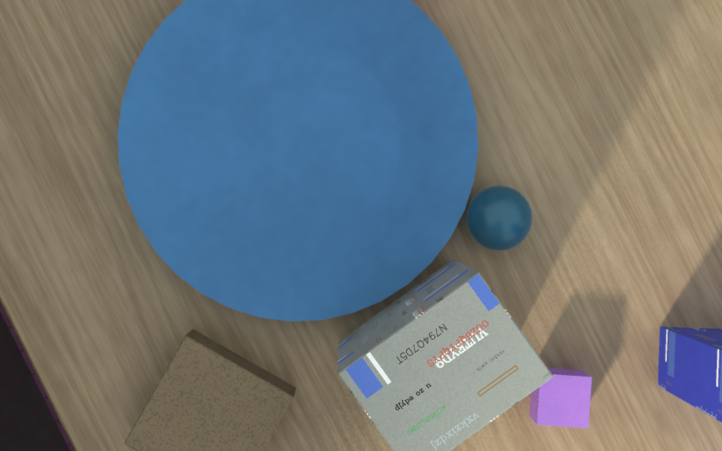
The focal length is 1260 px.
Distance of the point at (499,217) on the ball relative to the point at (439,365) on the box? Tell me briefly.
I'd say 151 millimeters.

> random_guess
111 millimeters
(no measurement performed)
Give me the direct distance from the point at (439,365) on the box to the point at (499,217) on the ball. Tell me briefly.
Around 151 millimeters.

